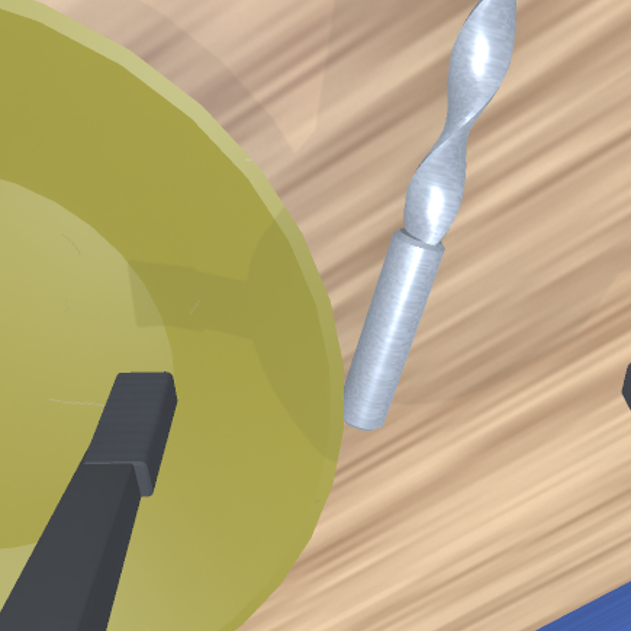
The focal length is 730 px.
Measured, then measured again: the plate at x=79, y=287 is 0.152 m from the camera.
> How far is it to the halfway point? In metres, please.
0.076 m
